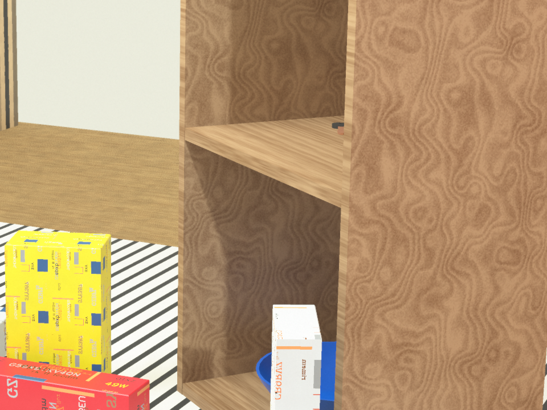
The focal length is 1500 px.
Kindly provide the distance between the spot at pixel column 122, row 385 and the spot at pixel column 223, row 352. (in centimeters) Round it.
14

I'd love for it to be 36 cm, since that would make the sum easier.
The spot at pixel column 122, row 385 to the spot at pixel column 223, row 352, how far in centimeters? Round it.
14

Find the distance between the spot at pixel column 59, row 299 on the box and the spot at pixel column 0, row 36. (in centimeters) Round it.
487

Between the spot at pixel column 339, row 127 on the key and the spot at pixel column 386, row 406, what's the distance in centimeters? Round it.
33

